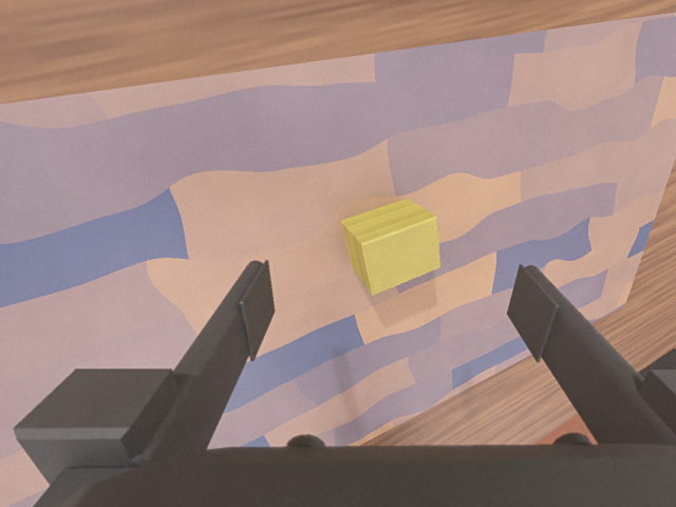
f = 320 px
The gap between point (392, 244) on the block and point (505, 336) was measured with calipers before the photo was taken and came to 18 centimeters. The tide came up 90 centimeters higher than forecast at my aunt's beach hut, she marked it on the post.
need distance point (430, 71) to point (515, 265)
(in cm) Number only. 15
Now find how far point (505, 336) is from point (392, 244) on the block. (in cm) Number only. 18
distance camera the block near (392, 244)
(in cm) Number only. 14
